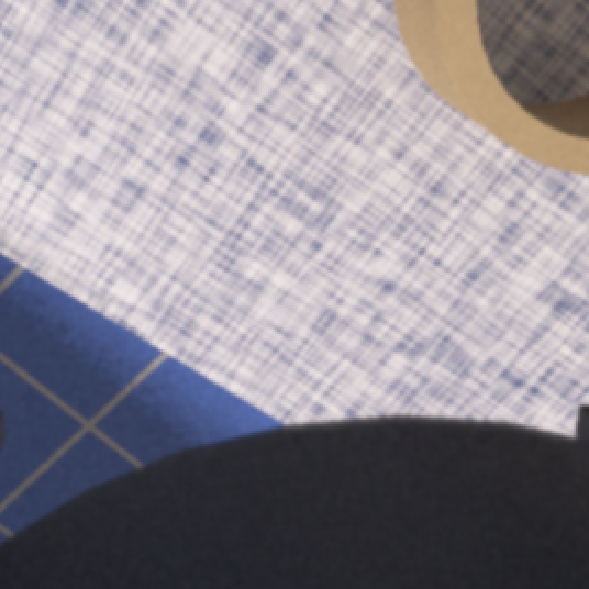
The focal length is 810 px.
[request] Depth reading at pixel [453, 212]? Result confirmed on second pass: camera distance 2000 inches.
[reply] It looks closer to 10.2 inches, so I'd double-check that 2000 inches.
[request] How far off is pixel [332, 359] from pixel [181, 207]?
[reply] Approximately 2.9 inches.
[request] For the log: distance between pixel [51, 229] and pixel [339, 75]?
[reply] Approximately 4 inches.
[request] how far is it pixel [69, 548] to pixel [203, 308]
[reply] Approximately 8.8 inches.
